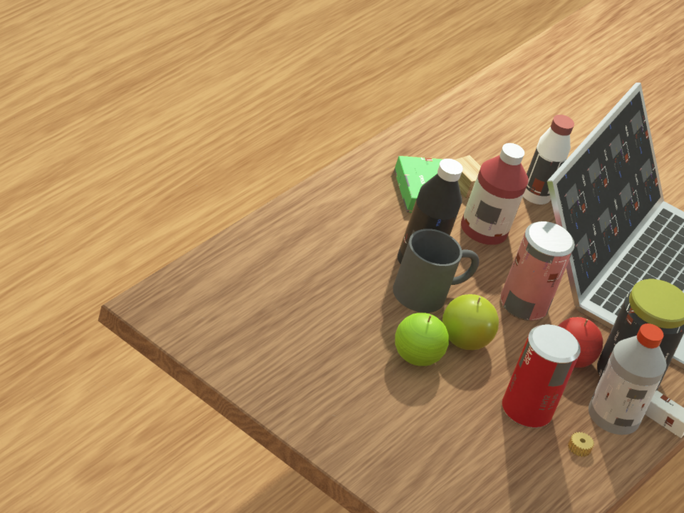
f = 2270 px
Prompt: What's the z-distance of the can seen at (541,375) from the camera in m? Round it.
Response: Approximately 2.8 meters.

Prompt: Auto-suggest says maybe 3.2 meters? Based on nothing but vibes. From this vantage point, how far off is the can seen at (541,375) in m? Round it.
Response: Roughly 2.8 meters.

